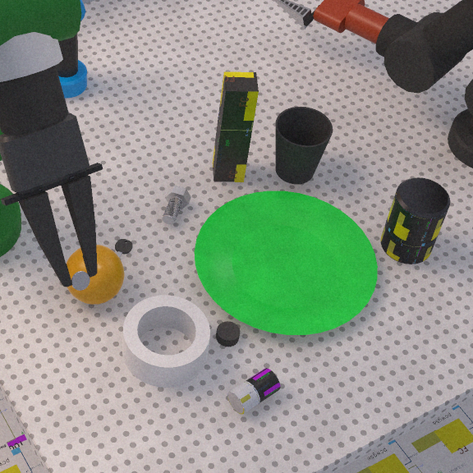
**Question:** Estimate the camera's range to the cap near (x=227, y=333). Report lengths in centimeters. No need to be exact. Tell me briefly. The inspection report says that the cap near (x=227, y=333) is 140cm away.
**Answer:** Depth: 140cm.

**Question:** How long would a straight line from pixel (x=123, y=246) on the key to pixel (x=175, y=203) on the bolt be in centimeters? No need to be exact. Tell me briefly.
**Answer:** Straight line: 10cm.

